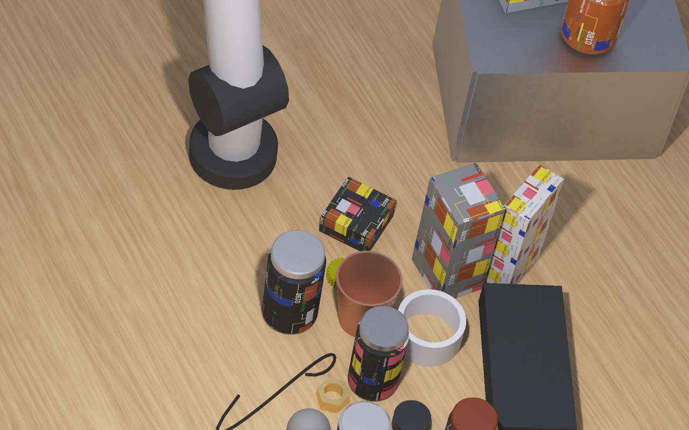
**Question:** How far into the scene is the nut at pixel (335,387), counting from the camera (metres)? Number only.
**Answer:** 2.55

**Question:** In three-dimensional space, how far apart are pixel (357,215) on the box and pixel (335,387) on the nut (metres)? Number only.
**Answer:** 0.26

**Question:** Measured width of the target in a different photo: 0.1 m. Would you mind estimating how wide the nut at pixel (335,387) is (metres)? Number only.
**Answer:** 0.04

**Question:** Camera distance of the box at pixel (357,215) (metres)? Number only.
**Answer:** 2.68

